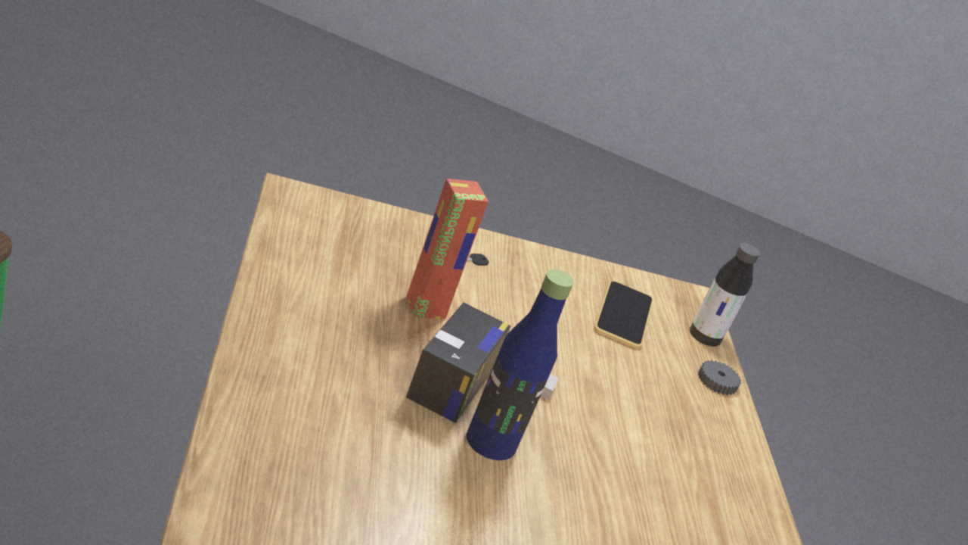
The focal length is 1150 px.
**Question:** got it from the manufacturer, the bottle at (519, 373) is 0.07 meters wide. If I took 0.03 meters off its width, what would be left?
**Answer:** 0.04 meters

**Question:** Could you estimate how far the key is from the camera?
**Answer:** 1.92 meters

